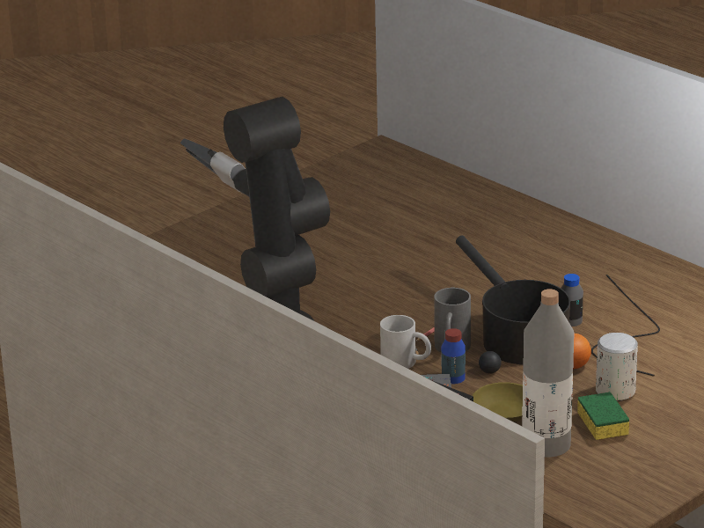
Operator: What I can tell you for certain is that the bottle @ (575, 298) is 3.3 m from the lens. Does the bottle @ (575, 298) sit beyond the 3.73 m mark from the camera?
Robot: No
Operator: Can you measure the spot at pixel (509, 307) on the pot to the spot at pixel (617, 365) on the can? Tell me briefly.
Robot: I get 0.27 m.
